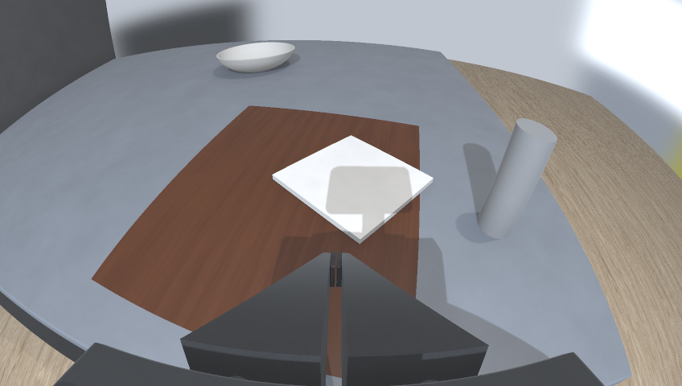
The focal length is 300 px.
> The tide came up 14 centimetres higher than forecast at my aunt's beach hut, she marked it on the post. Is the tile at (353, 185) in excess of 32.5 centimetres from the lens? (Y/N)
N
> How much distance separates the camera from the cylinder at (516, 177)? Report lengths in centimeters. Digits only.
17.5
